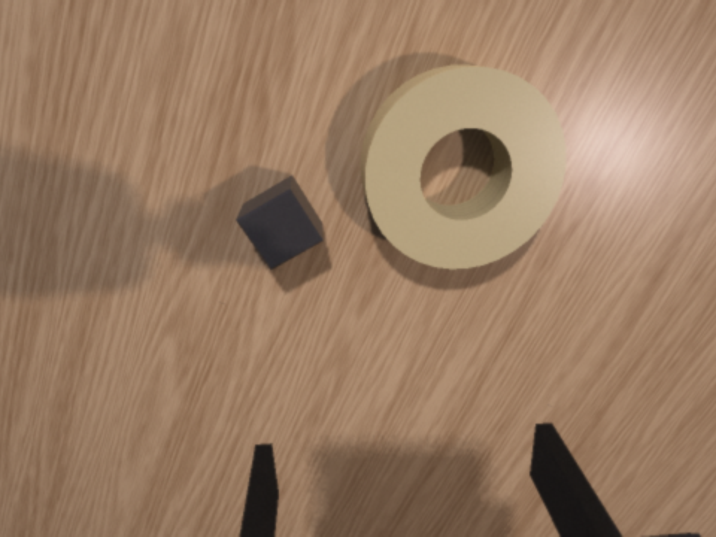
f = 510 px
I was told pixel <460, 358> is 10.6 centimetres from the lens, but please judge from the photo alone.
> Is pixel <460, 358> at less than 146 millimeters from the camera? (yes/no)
No.
